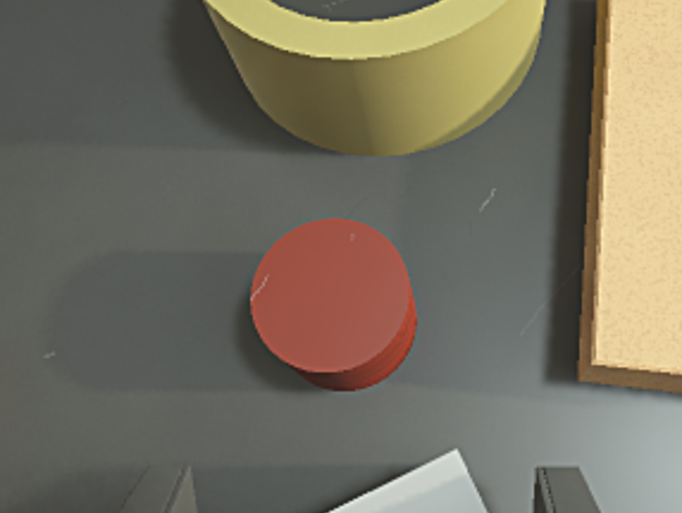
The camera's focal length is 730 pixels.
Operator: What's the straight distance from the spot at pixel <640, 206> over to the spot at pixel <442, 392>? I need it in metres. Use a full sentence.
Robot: Measured in 3D, the distance from the spot at pixel <640, 206> to the spot at pixel <442, 392> is 0.067 meters.
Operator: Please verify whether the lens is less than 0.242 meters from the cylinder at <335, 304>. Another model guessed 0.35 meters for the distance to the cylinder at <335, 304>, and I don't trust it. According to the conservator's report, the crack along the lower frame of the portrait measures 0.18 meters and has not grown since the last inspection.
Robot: Yep
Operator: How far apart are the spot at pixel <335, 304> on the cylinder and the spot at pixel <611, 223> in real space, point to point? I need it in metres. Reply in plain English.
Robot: Straight-line distance, the spot at pixel <335, 304> on the cylinder to the spot at pixel <611, 223>: 0.069 meters.
